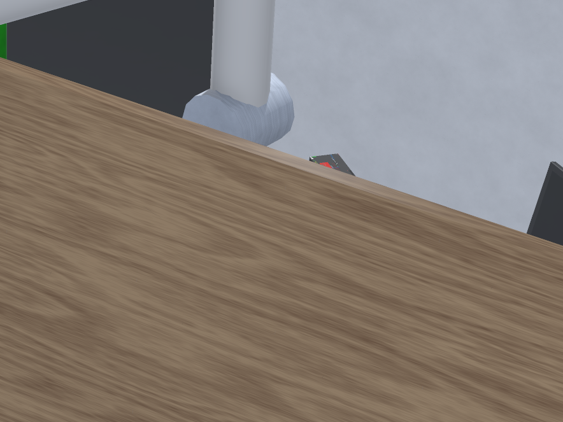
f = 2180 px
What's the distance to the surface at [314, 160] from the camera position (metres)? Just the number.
3.1
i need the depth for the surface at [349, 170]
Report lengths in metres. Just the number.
3.08
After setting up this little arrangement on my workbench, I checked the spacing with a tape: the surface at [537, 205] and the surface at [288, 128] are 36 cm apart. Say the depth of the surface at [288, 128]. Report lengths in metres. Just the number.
2.98
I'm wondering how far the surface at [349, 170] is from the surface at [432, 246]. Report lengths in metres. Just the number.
1.08
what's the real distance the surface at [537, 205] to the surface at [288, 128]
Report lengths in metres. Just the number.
0.36
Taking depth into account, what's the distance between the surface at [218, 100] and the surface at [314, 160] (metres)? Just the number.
0.31
